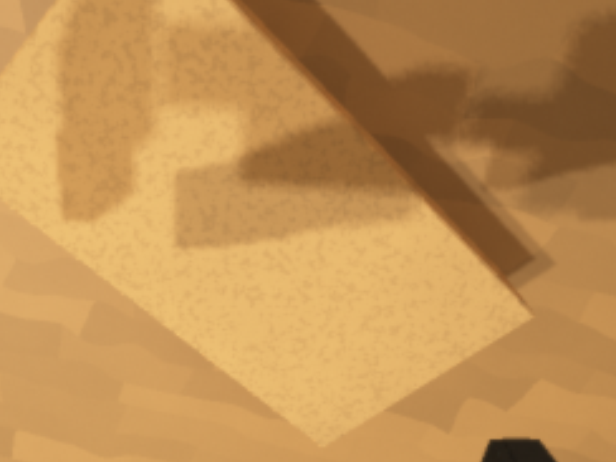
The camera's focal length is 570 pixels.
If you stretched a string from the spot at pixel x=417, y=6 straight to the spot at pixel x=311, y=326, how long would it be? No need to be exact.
~10 centimetres

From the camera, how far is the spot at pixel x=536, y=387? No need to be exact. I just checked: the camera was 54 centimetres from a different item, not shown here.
~25 centimetres

